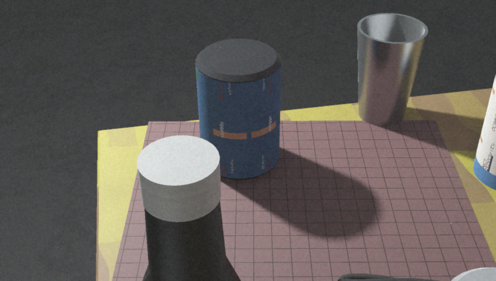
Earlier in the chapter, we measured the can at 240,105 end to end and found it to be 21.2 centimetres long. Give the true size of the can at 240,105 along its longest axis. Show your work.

Actual size = 21.2 cm (given)
There's nothing to calculate: the length is 21.2 cm.
